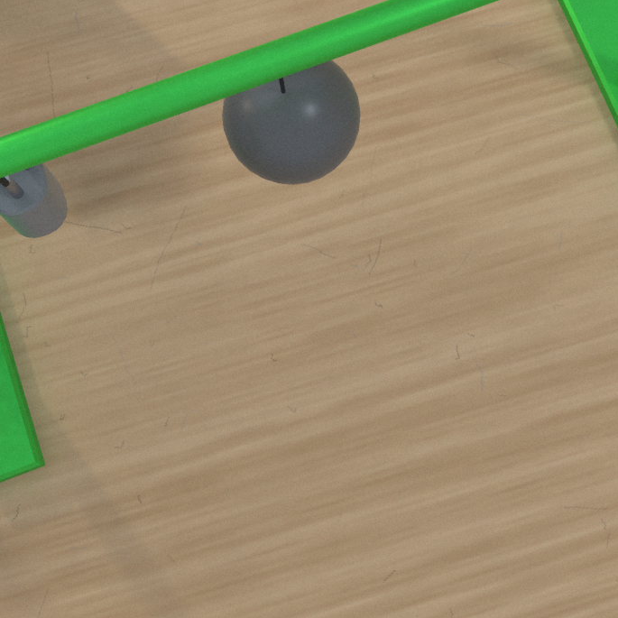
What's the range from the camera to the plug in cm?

~45.7 cm

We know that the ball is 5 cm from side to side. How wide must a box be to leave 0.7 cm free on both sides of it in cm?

6.4 cm

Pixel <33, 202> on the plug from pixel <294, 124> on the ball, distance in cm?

~9.8 cm

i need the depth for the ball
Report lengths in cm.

~42.7 cm

